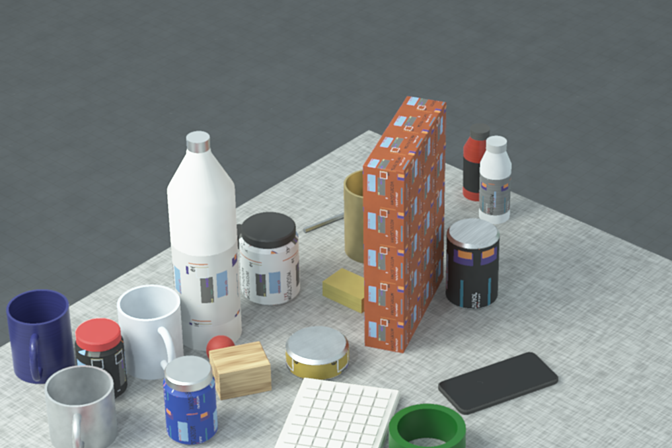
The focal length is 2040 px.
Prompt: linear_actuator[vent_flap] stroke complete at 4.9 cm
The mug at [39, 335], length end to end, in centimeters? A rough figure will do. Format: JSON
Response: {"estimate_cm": 12}

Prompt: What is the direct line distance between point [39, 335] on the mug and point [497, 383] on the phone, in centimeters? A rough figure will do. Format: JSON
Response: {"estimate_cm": 60}

